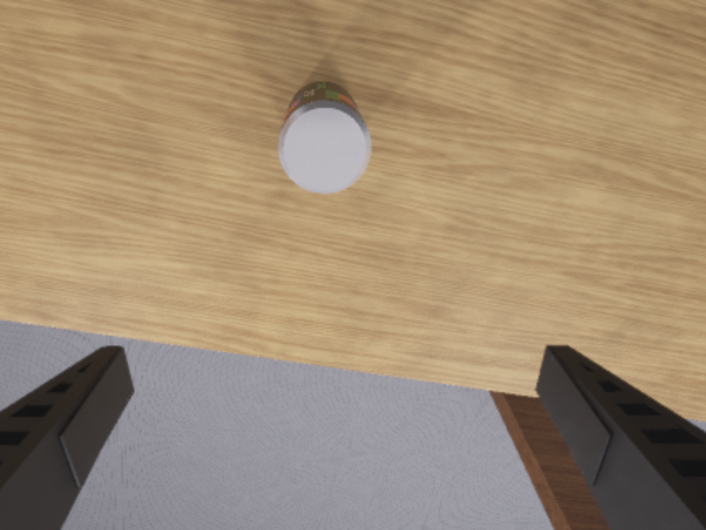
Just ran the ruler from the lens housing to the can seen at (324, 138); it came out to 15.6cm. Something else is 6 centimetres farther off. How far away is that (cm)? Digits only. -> 21.6
